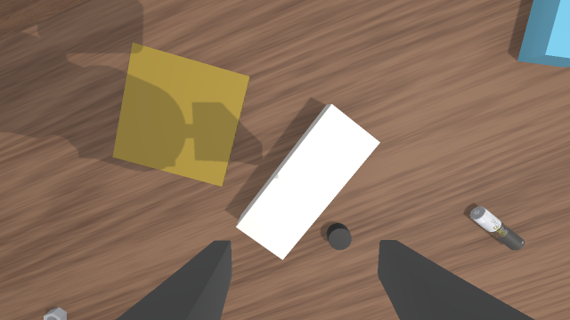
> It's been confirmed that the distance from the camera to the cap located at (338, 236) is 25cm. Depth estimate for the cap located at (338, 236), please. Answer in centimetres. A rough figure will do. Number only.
25
